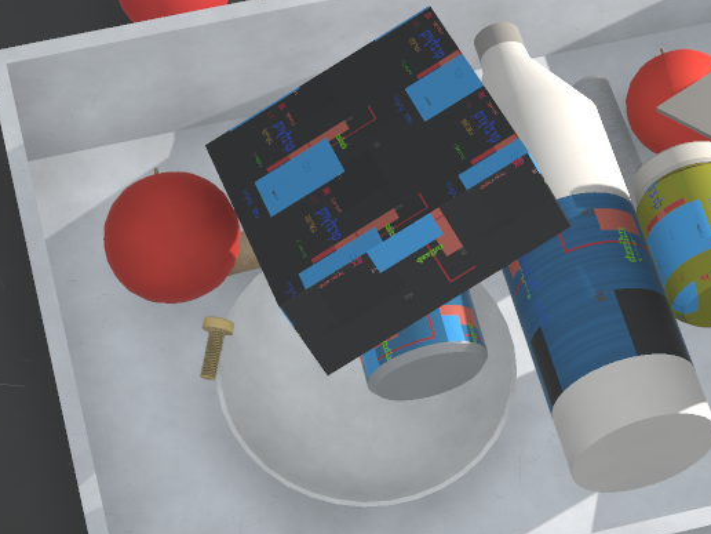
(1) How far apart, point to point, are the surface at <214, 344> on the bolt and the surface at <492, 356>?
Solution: 0.17 m
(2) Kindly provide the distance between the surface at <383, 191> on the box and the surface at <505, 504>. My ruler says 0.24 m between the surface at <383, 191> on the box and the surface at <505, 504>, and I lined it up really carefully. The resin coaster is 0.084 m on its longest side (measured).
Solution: 0.24 m
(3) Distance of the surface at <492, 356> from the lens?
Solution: 1.5 m
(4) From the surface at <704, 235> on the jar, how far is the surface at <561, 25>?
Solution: 0.25 m
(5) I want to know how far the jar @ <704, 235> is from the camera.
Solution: 1.41 m
